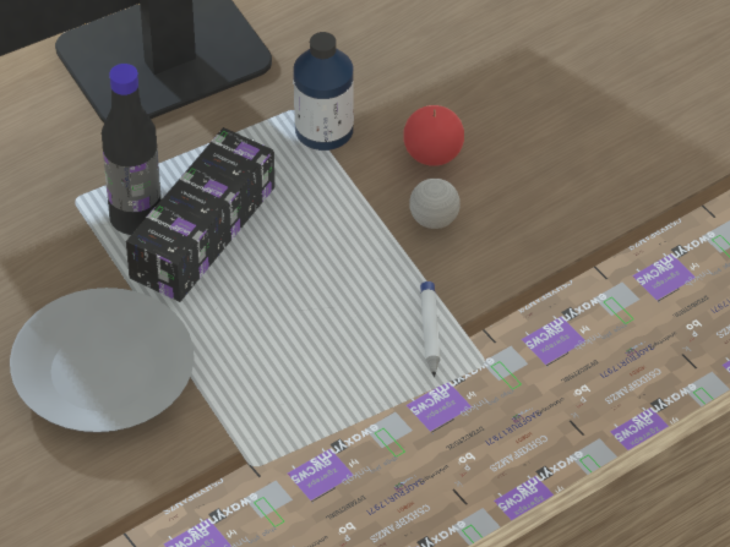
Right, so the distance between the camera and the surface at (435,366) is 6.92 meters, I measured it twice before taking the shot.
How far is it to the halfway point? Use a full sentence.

Going by the figure you gave, it's 3.46 meters.

